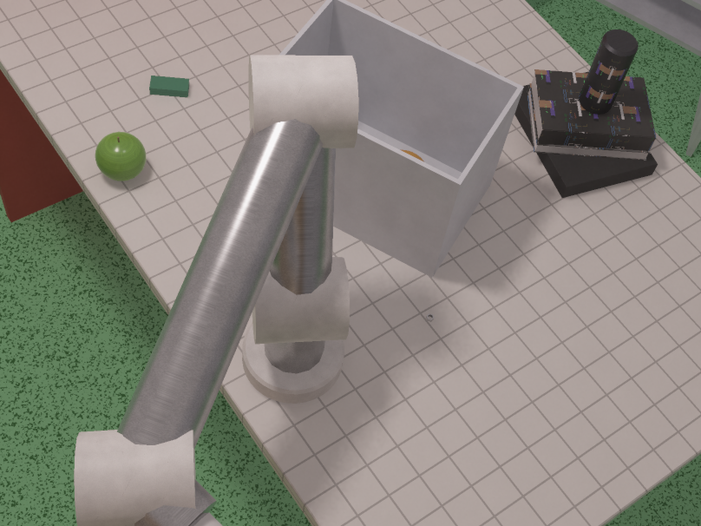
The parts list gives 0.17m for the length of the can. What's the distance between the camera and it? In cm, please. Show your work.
Real size = 17.0 cm (given)
Endpoints: (589, 111), (625, 31)
Size in pixels = √((625 − 589)² + (111 − 31)²) = 88 px
Focal length ≈ 1060 px
Depth = focal length × real size ÷ size in pixels = 1060 × 17.0 ÷ 88 = 204.8 cm
